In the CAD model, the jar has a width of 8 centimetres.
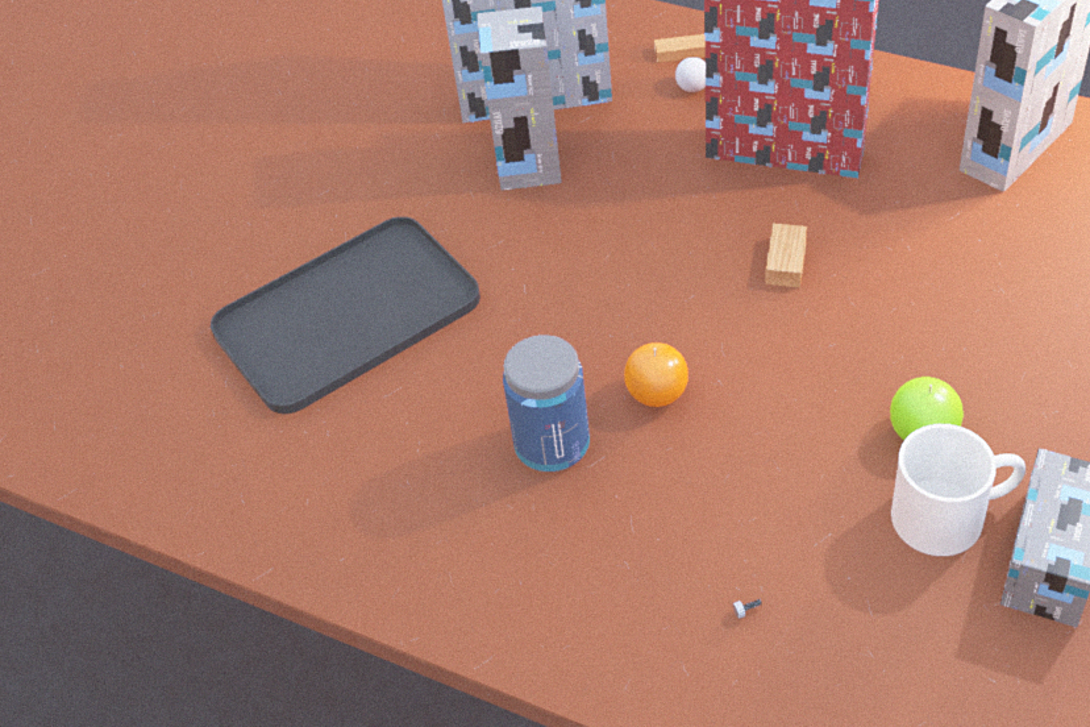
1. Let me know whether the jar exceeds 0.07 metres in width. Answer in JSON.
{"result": true}
